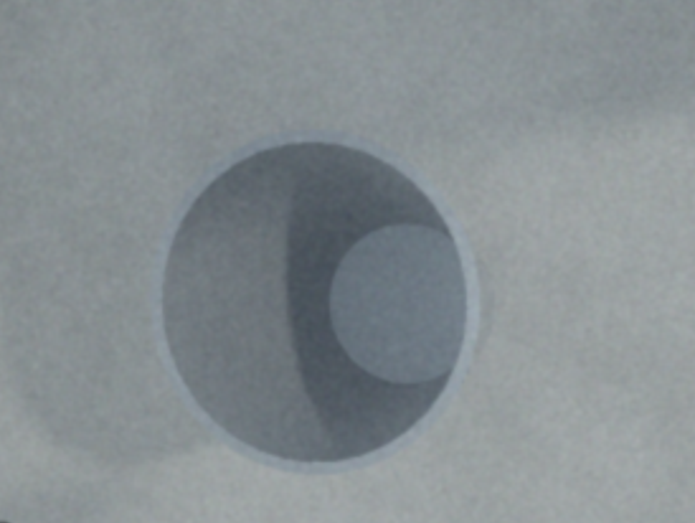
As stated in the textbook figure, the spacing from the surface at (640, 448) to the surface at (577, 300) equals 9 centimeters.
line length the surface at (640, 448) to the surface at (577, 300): 9 centimeters
